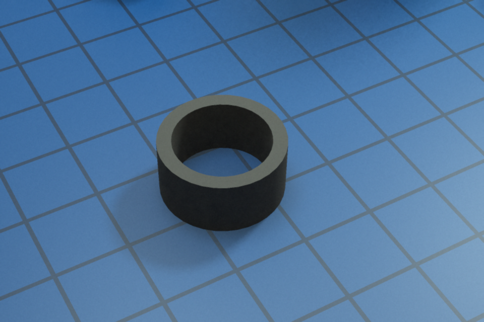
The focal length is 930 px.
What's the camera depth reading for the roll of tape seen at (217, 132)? 742mm
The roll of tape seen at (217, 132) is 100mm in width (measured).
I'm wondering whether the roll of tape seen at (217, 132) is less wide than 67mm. no
